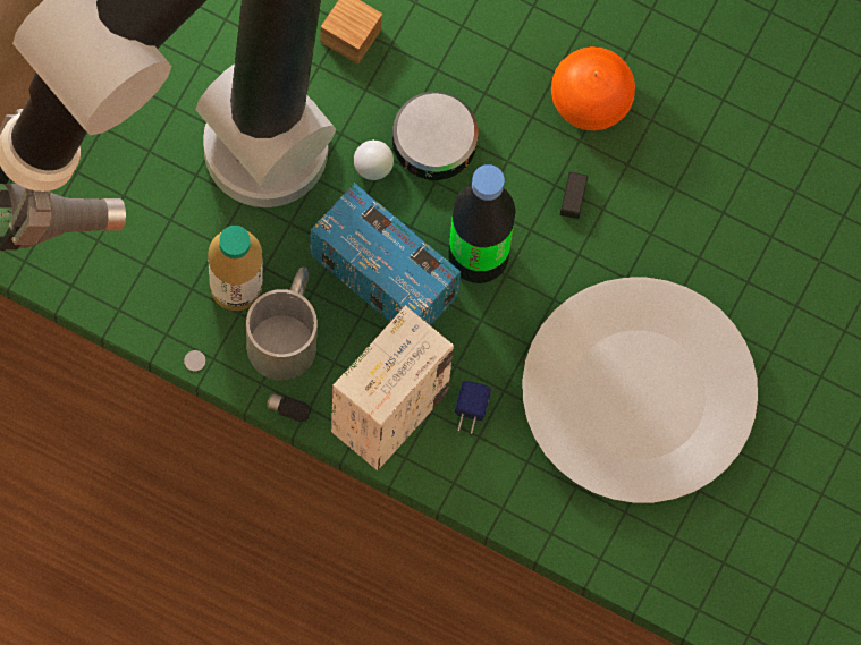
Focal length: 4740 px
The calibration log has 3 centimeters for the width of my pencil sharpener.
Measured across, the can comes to 8 centimeters.
